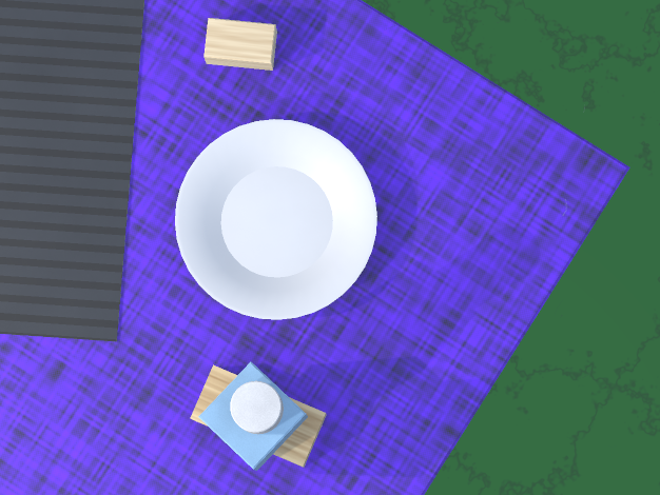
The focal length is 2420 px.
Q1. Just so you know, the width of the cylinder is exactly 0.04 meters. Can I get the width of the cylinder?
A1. 0.04 meters

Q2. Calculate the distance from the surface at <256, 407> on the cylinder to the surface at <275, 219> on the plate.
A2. about 0.21 meters

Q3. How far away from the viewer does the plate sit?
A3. about 1.99 meters

